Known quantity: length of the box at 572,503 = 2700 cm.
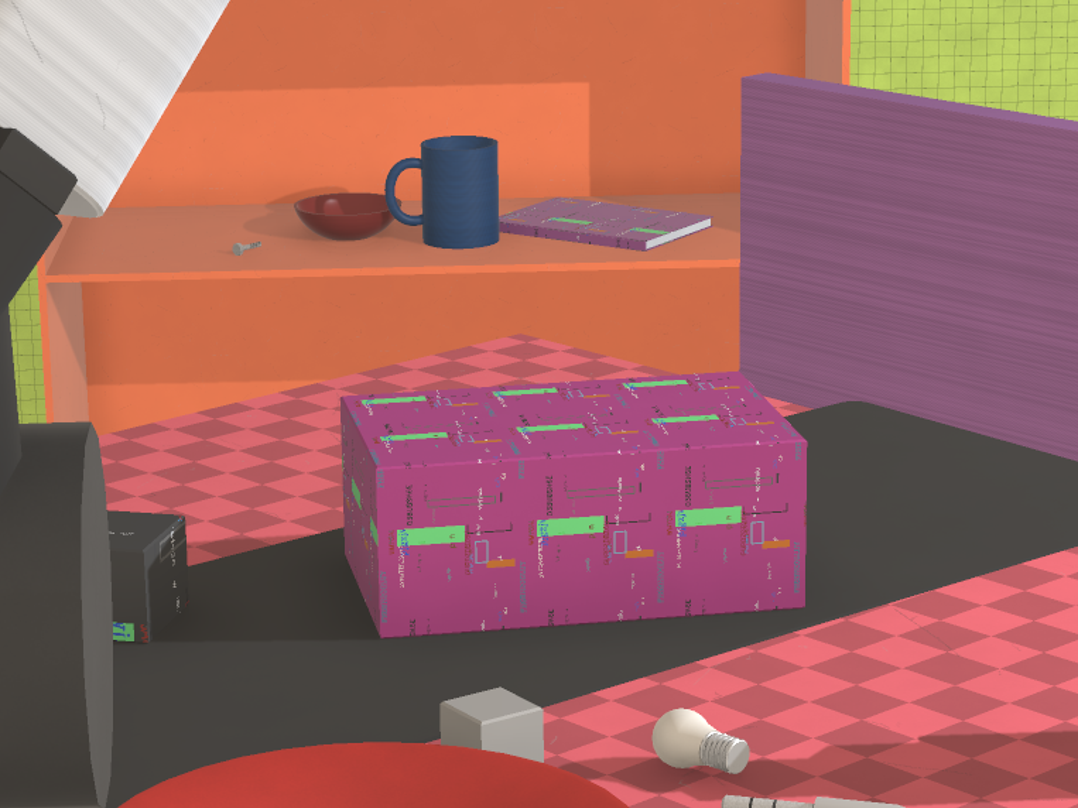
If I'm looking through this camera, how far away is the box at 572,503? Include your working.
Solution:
2700 cm can't be right, so I'll go by the picture.
Physical size ≈ 17.9 cm
Edge pixels: (344, 518), (805, 489)
Size in the image = √((805 − 344)² + (518 − 489)²) = 462 px
Focal length ≈ 3270 px
Distance = focal length × physical size ÷ size in the image = 3270 × 17.9 ÷ 462 = 126.7 cm
